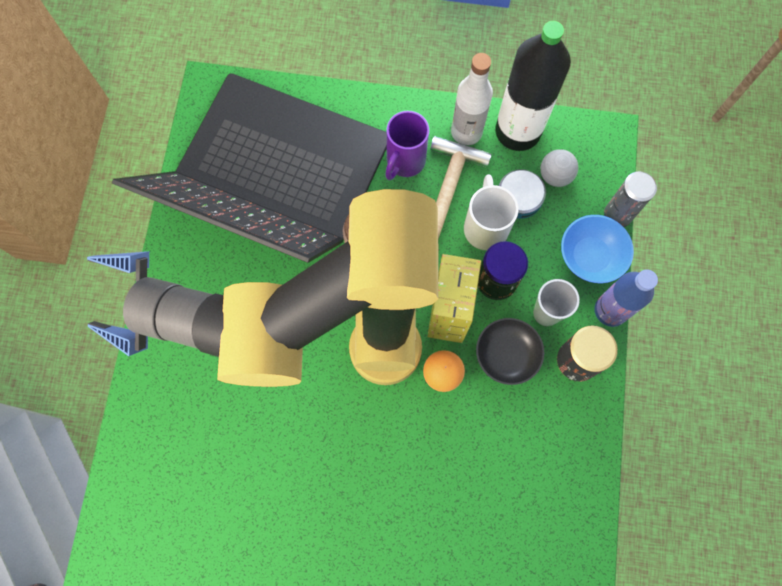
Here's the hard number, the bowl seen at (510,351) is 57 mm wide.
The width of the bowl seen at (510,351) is 57 mm.
